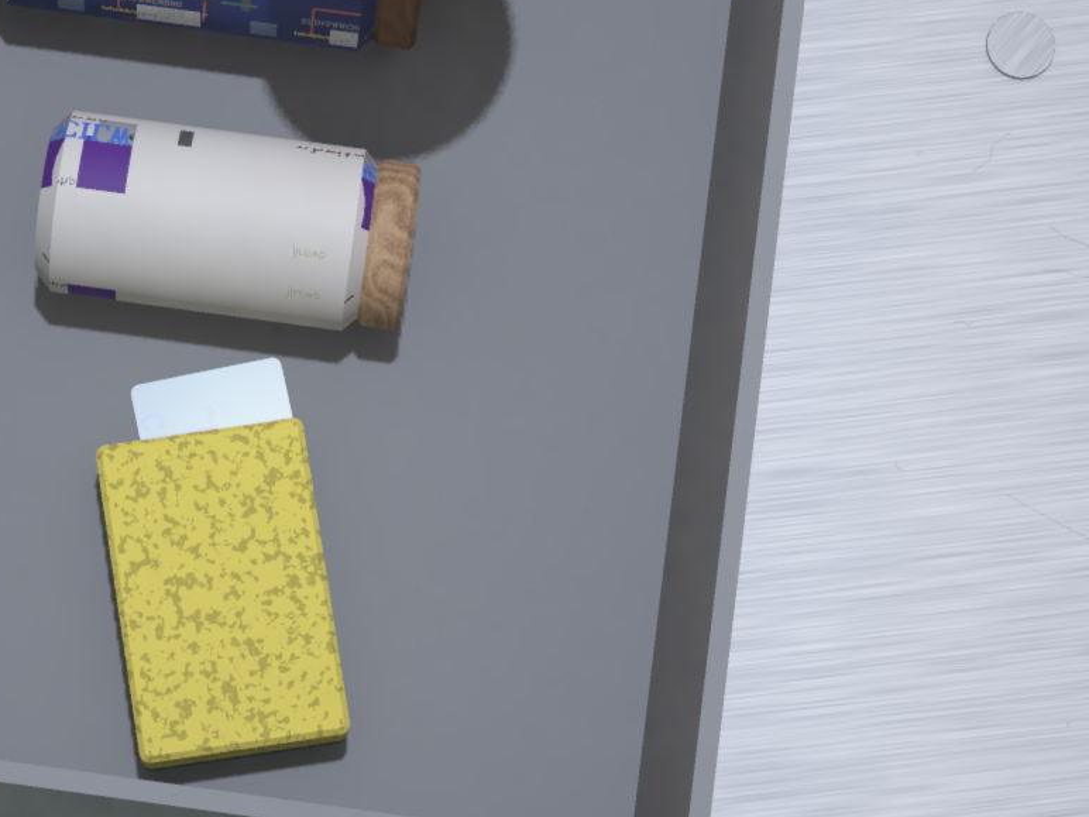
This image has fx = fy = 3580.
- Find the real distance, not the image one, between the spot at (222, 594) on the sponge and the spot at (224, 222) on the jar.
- It comes to 0.13 metres.
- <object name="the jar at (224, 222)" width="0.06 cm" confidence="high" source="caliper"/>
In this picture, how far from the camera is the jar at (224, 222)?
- Somewhere near 1.21 metres.
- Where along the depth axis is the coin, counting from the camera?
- The depth is 1.29 metres.
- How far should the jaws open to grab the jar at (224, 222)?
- I think there's been a mix-up: it looks like 0.06 metres, not 0.06 cm.
